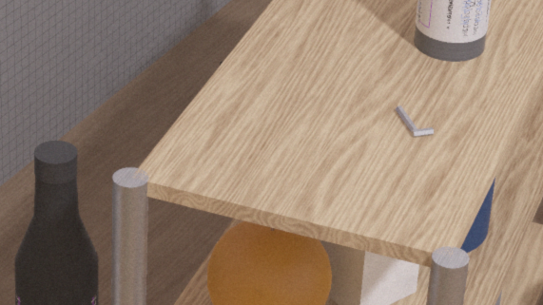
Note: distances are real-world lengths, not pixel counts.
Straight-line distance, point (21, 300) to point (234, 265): 21 centimetres.
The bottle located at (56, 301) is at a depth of 136 centimetres.
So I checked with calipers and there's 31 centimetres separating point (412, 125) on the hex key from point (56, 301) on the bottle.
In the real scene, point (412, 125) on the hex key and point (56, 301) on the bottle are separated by 31 centimetres, point to point.
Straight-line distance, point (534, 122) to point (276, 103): 36 centimetres.
